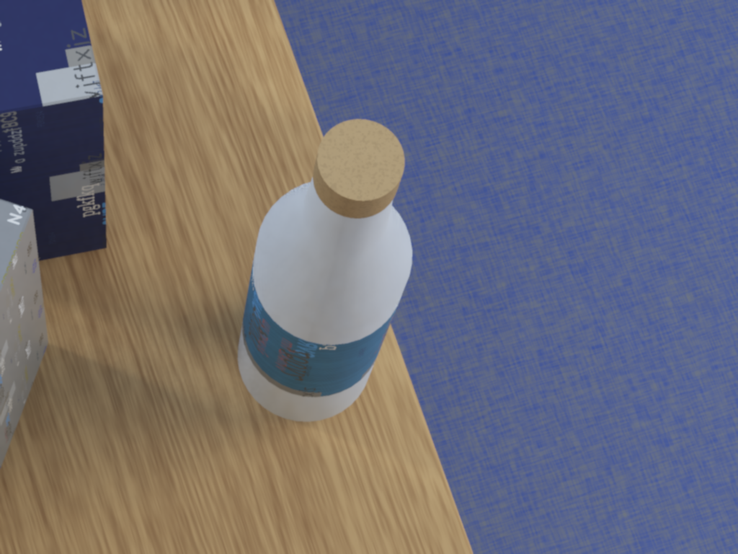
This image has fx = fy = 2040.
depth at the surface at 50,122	77cm.
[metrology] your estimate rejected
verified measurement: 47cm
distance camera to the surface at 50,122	47cm.
